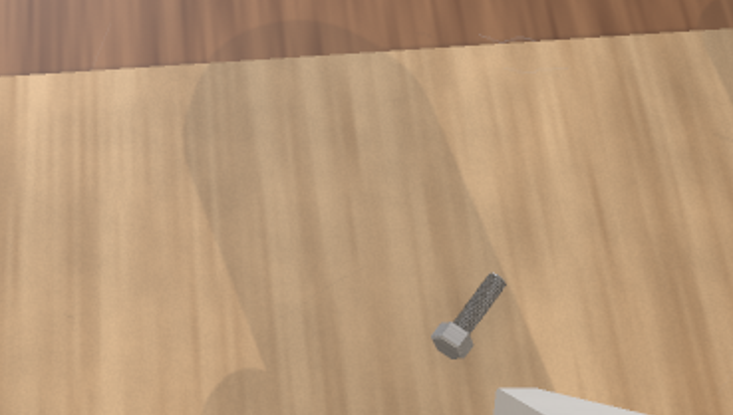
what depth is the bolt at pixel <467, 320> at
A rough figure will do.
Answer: Approx. 0.31m
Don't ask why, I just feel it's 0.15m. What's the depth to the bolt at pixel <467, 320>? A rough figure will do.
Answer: Approx. 0.31m
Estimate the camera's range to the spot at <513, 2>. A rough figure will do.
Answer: Approx. 0.38m
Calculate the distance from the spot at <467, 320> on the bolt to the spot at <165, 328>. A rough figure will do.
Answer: Approx. 0.08m
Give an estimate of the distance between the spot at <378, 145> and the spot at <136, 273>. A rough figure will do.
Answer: Approx. 0.08m
